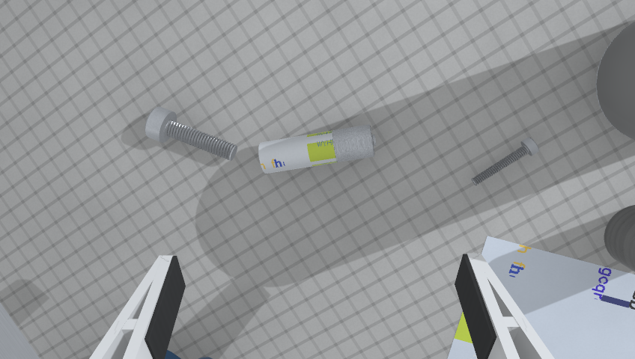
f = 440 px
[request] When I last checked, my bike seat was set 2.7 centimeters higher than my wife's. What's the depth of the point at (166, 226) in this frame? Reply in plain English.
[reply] The depth at the point at (166, 226) is 22 centimeters.
